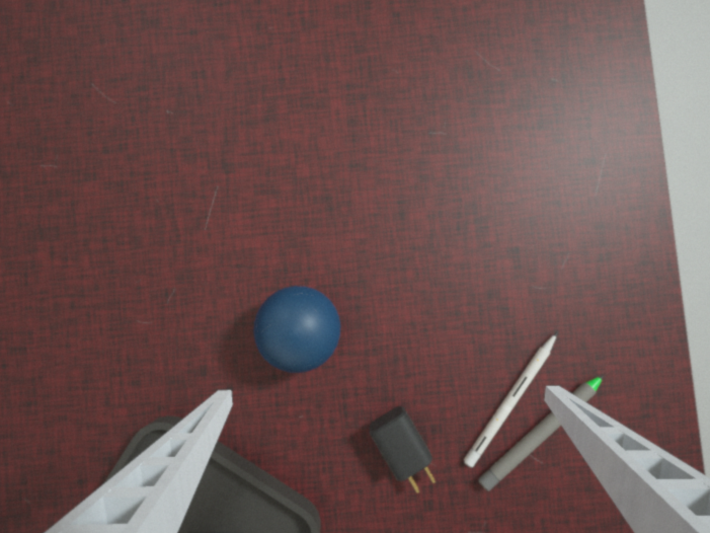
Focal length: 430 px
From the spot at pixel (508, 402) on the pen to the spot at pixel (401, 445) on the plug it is 8cm.
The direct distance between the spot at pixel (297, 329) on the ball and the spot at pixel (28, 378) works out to 21cm.
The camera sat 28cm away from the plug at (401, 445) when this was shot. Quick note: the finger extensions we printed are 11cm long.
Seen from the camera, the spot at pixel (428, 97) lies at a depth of 32cm.
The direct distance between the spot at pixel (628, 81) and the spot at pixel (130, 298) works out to 40cm.
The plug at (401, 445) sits 28cm from the camera.
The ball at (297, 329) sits 25cm from the camera.
